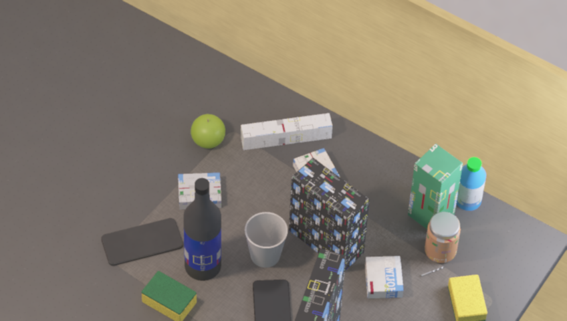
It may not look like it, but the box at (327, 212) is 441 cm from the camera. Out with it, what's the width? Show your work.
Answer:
Distance from the camera = 441.0 cm (given)
Edges: (291, 186), (364, 242)
Size in the image = √((364 − 291)² + (242 − 186)²) = 92 px
Focal length ≈ 2150 px
Real size = distance from the camera × size in the image / focal length = 441.0 × 92 / 2150 = 18.9 cm
